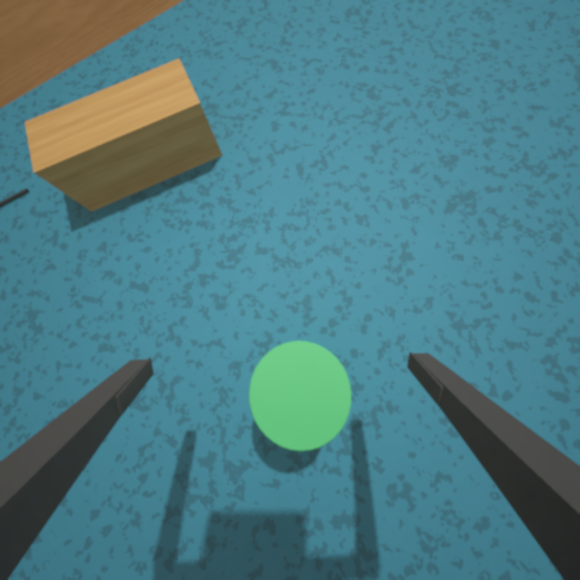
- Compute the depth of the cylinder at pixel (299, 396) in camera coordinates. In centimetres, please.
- 12.4 cm.
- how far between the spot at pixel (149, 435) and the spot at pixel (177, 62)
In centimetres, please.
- 30.7 cm.
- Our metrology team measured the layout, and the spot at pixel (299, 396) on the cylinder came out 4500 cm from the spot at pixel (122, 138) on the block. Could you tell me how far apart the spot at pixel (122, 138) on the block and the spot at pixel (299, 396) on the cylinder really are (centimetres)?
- 4500 cm can't be right. It looks like about 23.6 cm.
